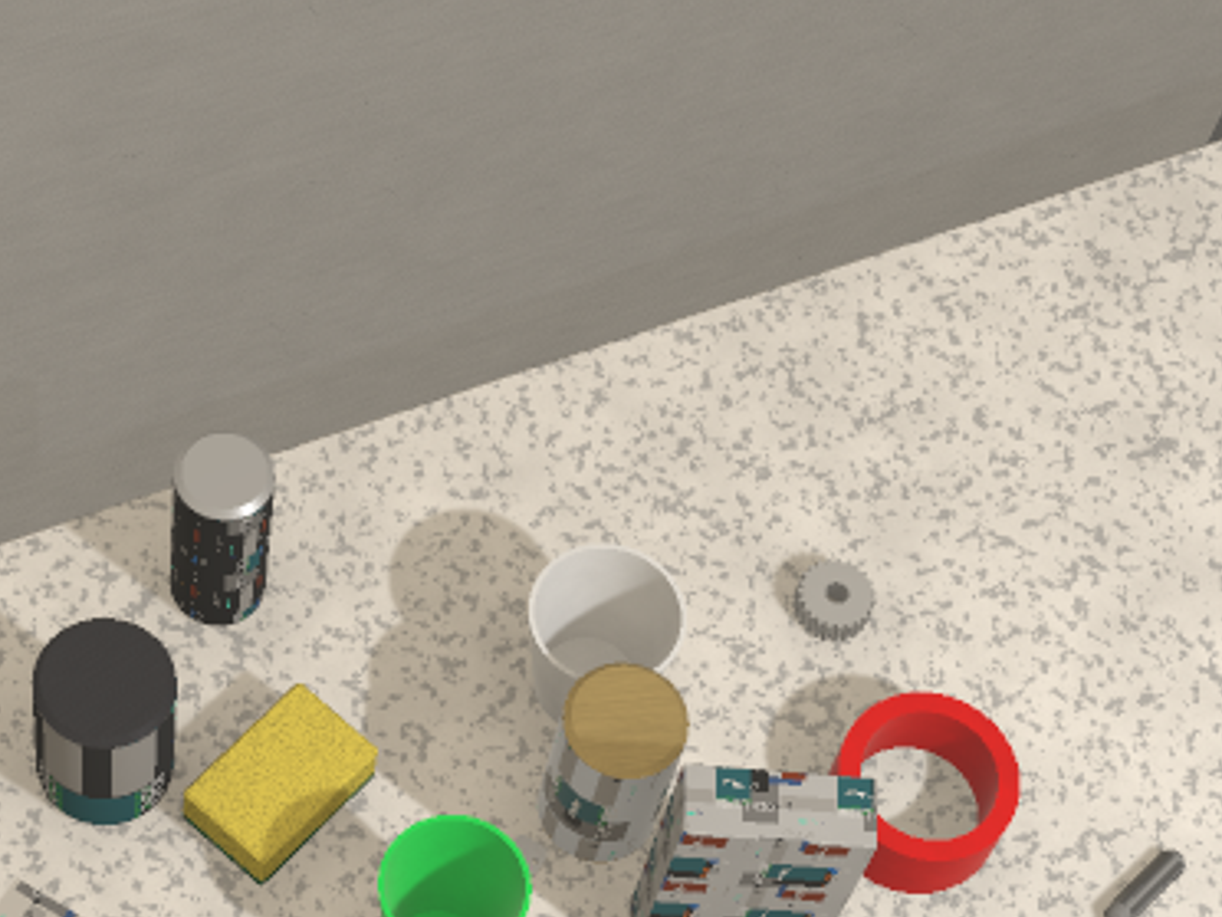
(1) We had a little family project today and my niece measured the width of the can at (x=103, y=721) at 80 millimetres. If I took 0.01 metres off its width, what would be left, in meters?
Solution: 0.07 metres
